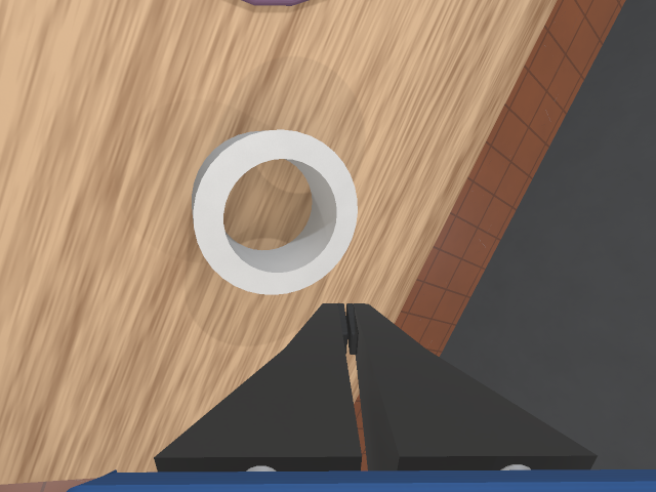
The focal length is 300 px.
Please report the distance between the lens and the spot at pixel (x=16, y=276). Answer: 18.9 cm.
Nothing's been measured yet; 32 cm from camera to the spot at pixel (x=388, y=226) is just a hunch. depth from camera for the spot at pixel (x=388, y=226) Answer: 29.5 cm.
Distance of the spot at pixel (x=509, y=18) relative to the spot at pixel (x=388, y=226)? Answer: 21.8 cm.
